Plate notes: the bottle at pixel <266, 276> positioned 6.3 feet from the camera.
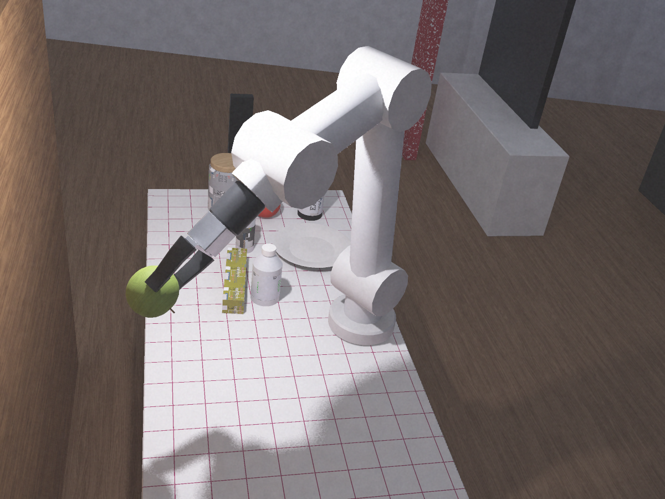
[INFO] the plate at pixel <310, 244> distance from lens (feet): 7.4
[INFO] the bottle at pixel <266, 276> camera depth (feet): 6.3
